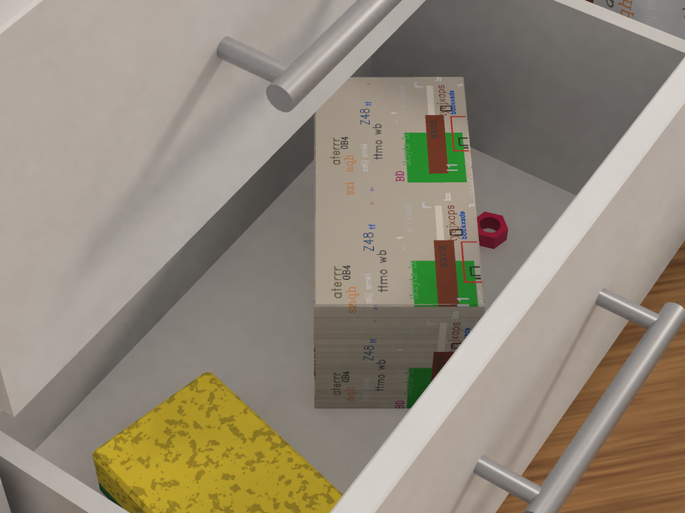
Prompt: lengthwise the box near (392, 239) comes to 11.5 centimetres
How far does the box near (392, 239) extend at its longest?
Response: 11.5 centimetres

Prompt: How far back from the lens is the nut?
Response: about 52.8 centimetres

